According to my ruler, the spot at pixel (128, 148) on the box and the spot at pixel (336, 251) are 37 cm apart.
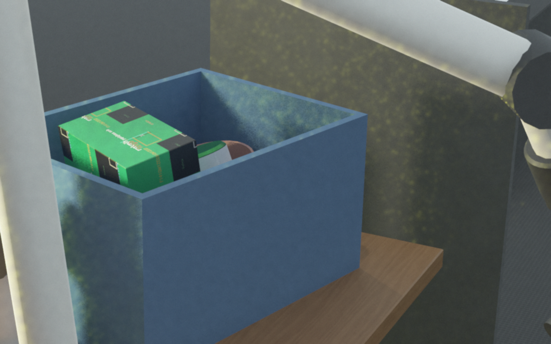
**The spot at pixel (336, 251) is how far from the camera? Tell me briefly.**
The depth is 178 cm.

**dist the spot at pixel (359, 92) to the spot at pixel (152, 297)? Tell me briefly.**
91 cm

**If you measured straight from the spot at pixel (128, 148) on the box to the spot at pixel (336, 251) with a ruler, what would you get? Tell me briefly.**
The stated value is 37 cm.

